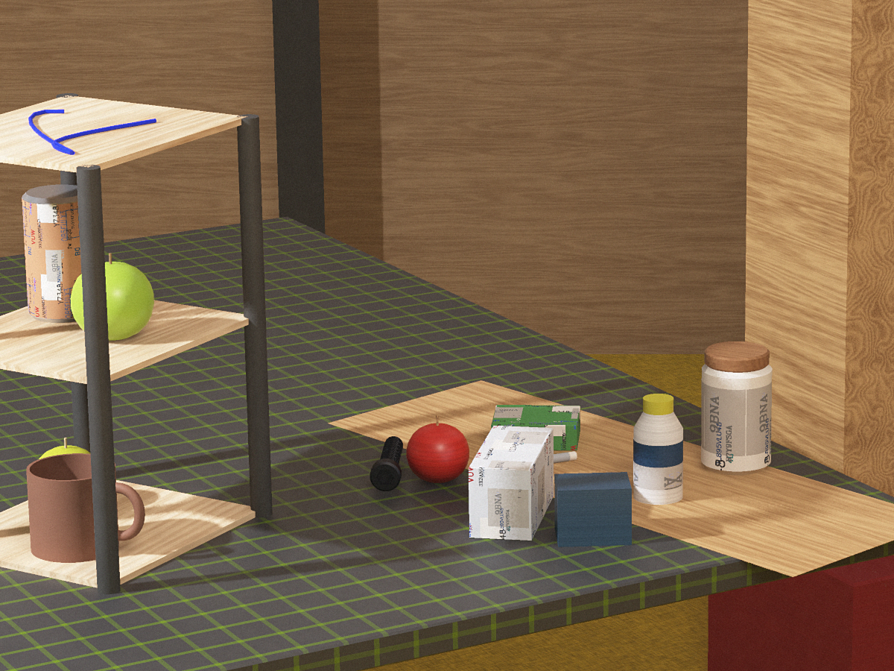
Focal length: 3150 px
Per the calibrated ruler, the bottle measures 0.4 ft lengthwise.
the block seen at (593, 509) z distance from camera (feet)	10.9
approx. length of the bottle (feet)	0.4
